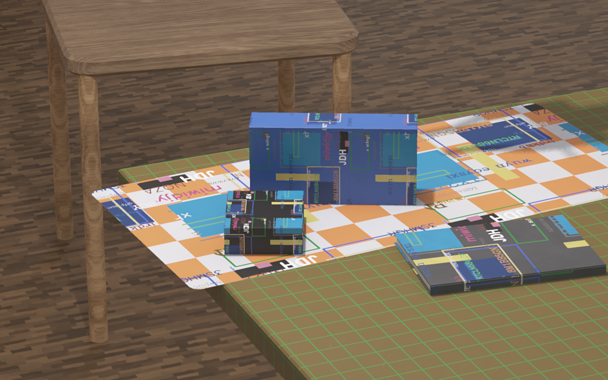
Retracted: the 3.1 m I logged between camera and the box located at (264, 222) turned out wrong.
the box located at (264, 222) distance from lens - 2.26 m
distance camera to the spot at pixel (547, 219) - 2.32 m
